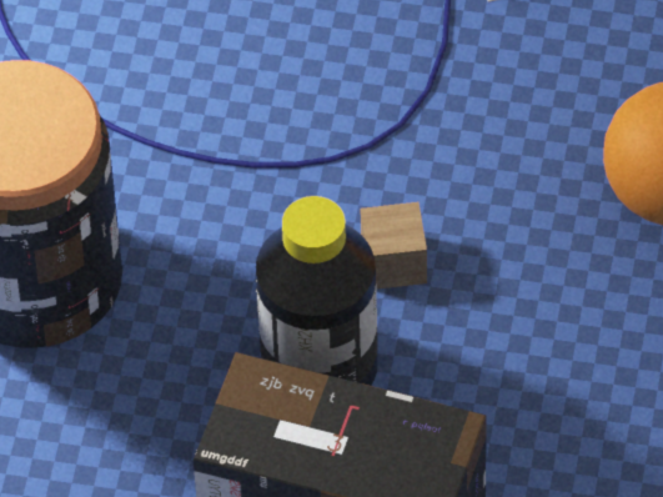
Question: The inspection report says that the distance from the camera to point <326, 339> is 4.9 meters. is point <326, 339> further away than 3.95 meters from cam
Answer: yes

